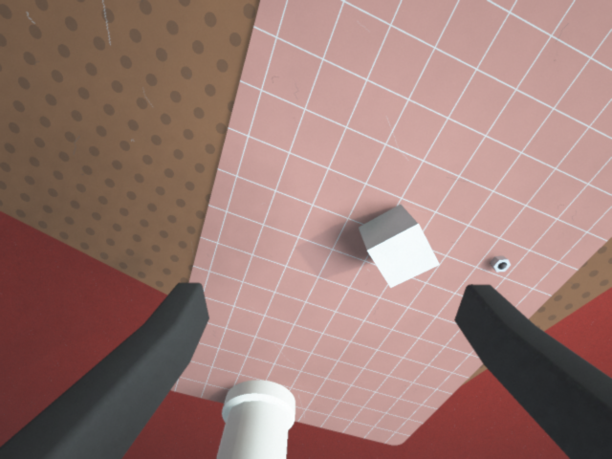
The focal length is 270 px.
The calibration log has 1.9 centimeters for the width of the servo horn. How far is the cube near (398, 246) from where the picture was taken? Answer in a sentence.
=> The range from the camera to the cube near (398, 246) is 19.7 centimeters.
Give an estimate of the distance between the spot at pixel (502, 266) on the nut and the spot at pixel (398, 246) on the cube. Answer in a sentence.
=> The straight-line distance between the spot at pixel (502, 266) on the nut and the spot at pixel (398, 246) on the cube is 12.6 centimeters.
